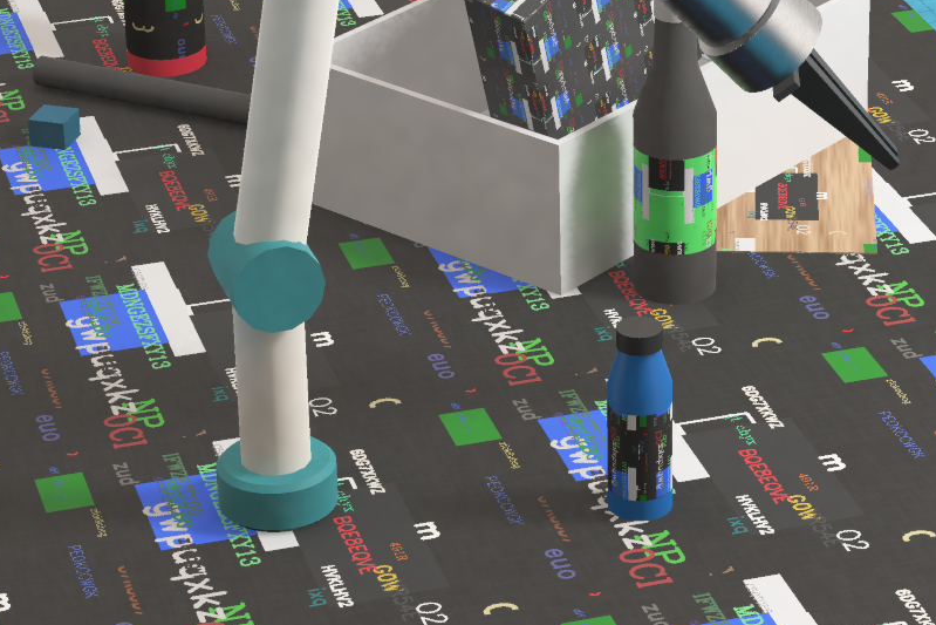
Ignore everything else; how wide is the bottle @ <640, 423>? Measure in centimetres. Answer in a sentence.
Measured across, the bottle @ <640, 423> comes to 4 centimetres.
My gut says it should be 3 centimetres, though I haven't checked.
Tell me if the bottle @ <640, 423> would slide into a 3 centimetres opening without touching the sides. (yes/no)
No.
